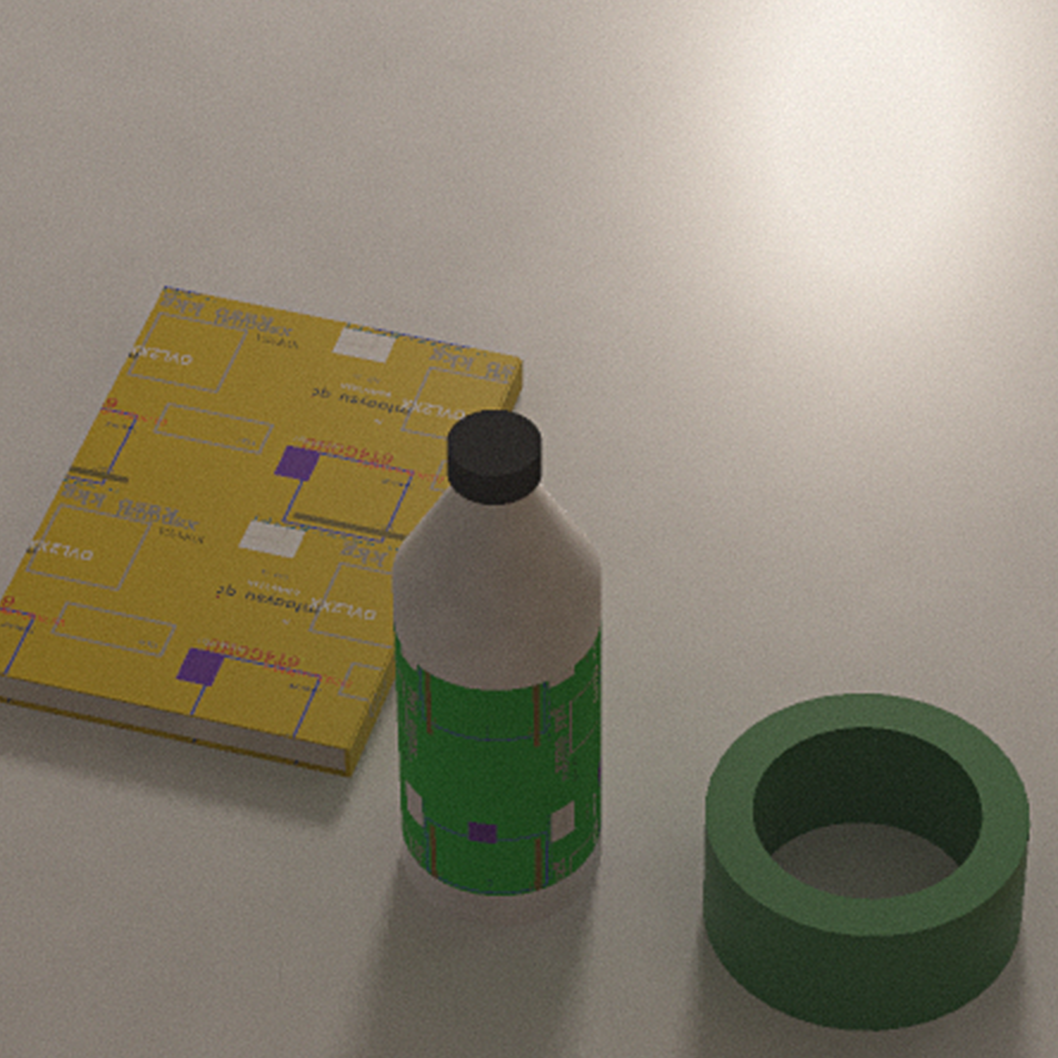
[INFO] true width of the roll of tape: 10 cm.
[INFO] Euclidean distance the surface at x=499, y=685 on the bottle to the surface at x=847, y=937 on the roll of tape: 14 cm.
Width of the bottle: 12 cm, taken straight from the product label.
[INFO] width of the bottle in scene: 12 cm.
